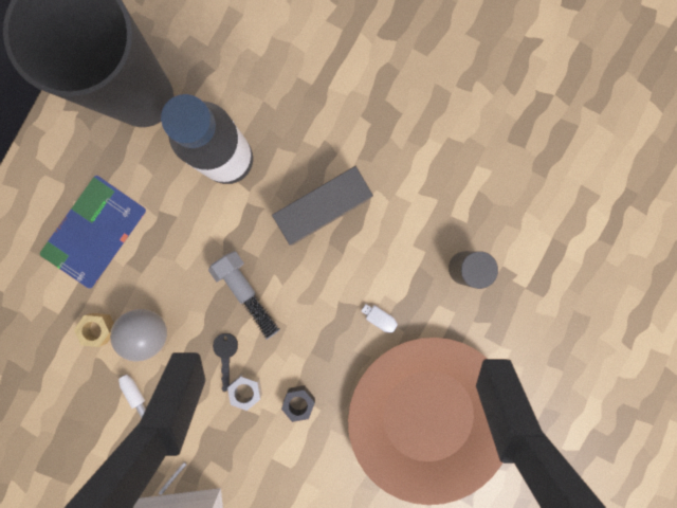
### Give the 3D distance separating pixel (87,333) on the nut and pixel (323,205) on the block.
0.232 meters

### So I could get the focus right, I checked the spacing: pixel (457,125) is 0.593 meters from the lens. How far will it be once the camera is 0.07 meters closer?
0.523 meters

